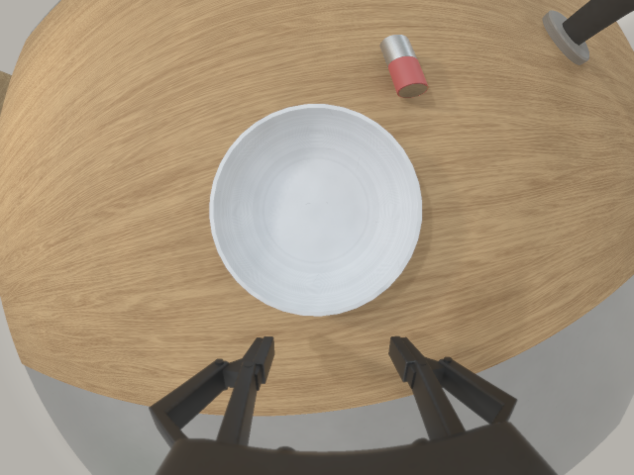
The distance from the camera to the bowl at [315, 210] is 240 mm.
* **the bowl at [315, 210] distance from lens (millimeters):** 240
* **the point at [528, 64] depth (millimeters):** 217
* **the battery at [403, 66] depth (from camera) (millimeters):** 200
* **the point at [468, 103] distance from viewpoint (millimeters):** 229
